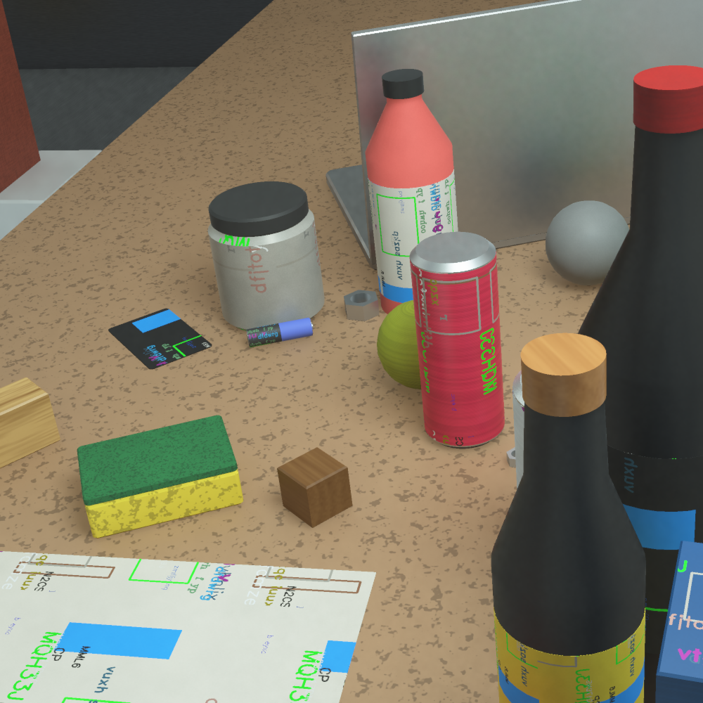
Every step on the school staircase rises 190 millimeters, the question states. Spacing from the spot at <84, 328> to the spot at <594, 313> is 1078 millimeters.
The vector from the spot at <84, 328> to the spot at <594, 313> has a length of 1078 millimeters.
